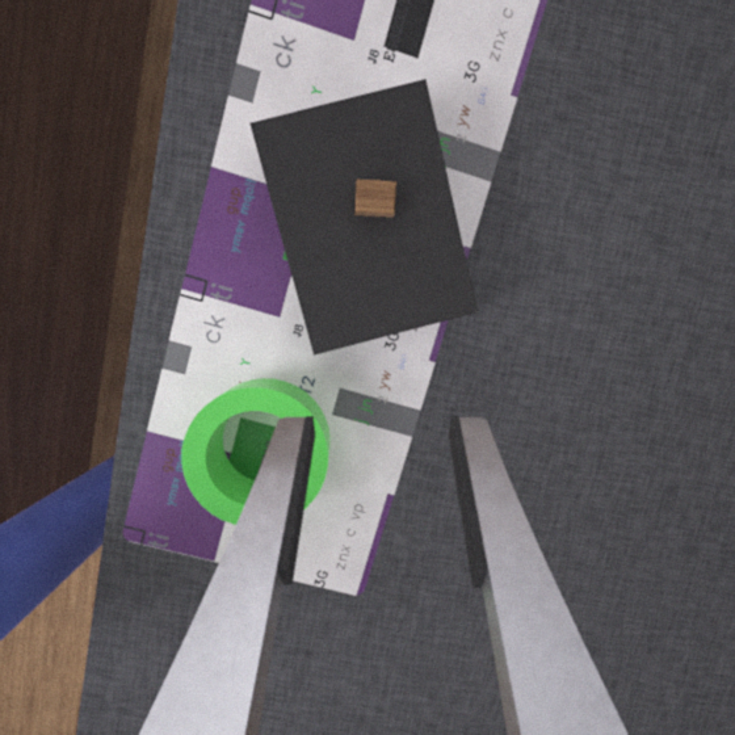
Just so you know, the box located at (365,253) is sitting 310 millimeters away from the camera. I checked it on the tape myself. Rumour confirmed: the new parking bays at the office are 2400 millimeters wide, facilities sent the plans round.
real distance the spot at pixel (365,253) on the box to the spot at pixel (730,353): 339 millimeters.
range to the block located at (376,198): 294 millimeters.
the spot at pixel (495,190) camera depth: 357 millimeters.
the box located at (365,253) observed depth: 310 millimeters.
